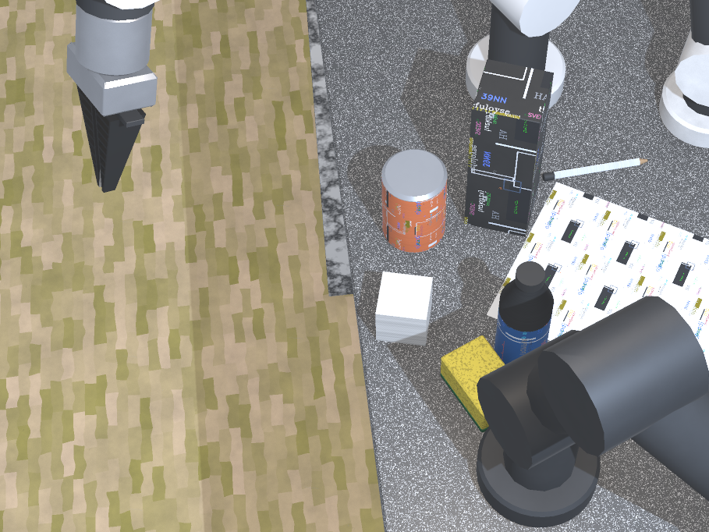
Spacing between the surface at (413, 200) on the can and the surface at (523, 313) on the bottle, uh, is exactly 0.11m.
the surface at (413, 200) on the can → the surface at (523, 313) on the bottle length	0.11m
